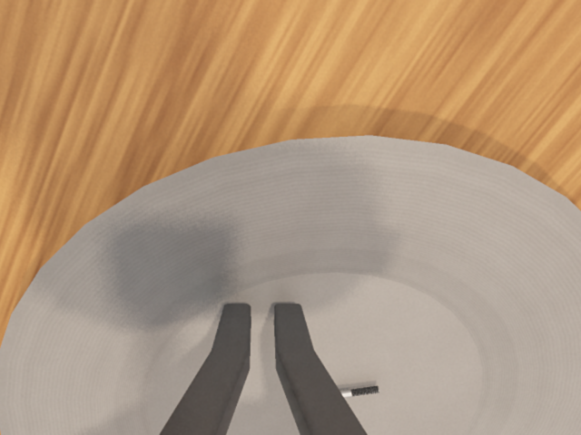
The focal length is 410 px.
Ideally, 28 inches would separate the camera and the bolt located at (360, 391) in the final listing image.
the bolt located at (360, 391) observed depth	6.3 inches.
